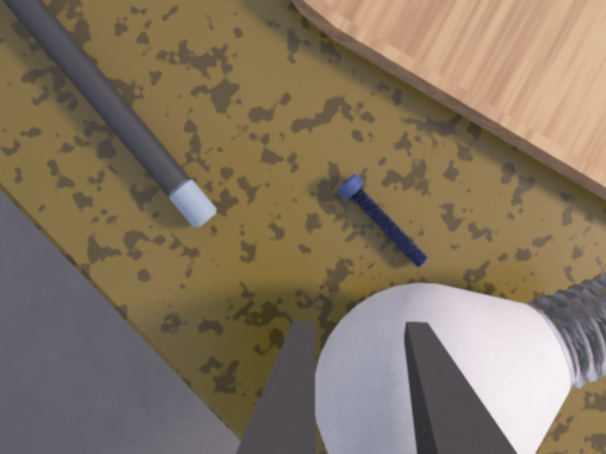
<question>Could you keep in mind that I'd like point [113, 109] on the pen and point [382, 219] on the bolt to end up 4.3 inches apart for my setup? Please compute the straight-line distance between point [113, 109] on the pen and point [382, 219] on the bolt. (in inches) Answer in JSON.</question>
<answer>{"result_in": 3.3}</answer>
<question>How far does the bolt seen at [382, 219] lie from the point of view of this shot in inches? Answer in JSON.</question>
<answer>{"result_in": 7.1}</answer>
